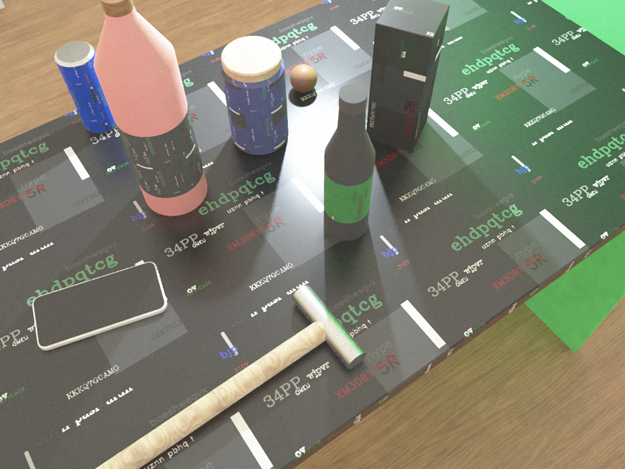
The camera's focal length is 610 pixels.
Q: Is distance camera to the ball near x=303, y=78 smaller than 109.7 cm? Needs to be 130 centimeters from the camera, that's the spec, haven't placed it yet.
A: Yep.
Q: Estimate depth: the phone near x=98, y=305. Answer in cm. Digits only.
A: 74.6
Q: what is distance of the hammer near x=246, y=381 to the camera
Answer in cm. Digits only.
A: 67.3
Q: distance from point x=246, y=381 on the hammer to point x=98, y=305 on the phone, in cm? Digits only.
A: 21.7
